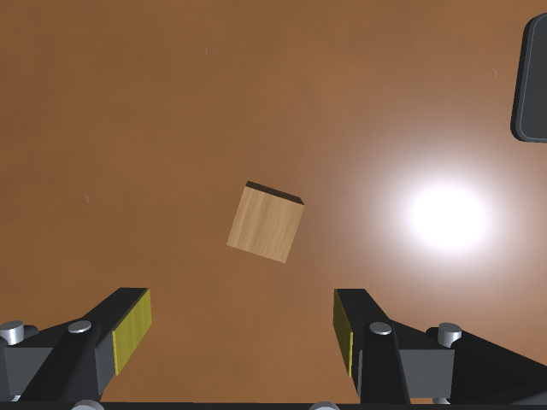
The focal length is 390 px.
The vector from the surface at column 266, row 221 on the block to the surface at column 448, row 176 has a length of 12 cm.
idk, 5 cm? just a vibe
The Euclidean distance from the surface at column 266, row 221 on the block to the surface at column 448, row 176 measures 12 cm.
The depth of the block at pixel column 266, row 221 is 20 cm.
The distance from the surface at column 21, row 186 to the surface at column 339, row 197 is 19 cm.
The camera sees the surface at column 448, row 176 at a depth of 23 cm.
